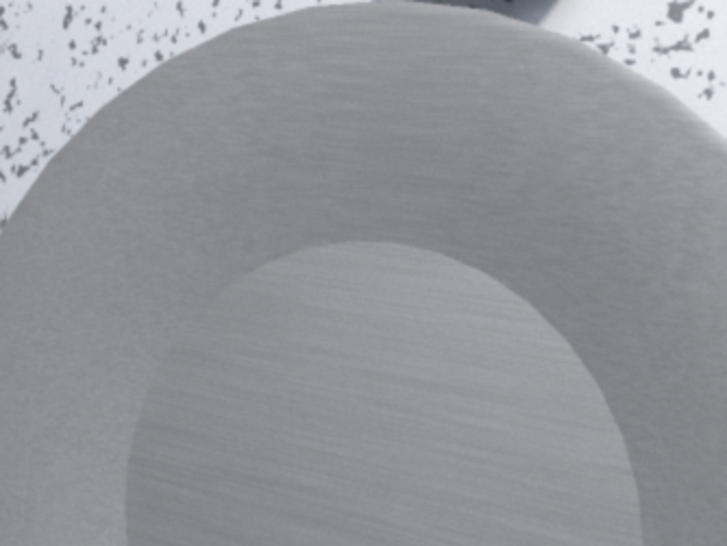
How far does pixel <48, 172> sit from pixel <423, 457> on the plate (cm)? I'd say 11.6 cm.
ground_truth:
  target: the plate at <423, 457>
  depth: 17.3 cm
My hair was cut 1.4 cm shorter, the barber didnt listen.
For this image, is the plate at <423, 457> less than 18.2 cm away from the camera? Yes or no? Yes
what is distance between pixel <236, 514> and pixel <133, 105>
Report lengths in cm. Straight line: 9.3 cm.
